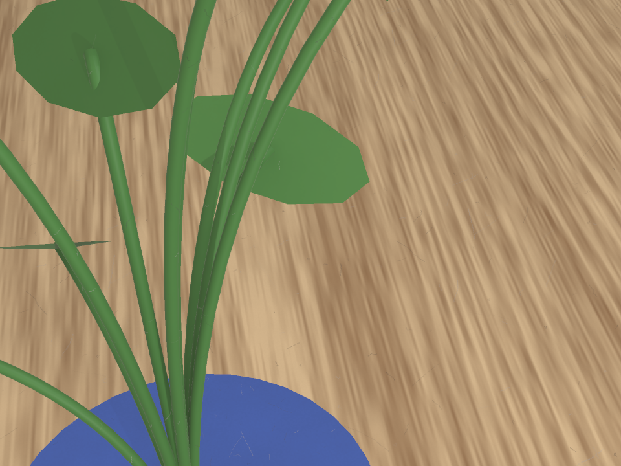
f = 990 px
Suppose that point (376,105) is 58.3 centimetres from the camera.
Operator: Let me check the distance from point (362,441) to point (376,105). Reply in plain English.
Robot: 23.9 centimetres
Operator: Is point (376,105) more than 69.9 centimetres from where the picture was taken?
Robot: No
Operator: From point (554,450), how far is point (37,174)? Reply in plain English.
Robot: It comes to 31.1 centimetres.
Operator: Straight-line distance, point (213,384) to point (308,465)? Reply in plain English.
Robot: I get 4.3 centimetres.
